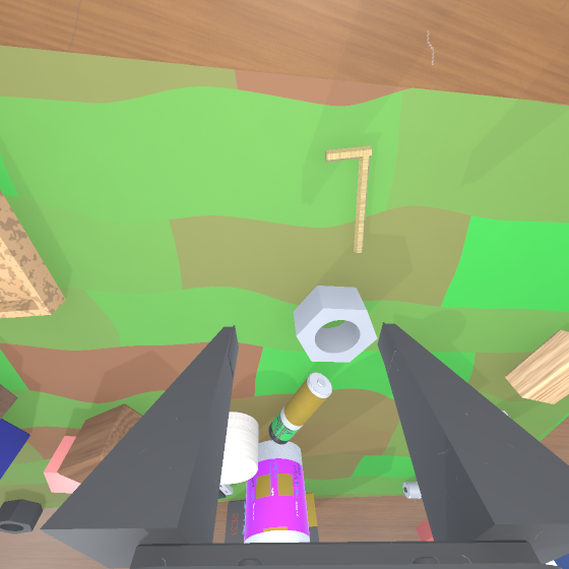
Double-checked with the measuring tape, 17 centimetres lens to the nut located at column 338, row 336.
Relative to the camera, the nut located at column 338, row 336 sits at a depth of 17 centimetres.
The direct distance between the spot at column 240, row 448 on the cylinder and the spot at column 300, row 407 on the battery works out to 5 centimetres.
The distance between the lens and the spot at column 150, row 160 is 12 centimetres.
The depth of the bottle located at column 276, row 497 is 21 centimetres.
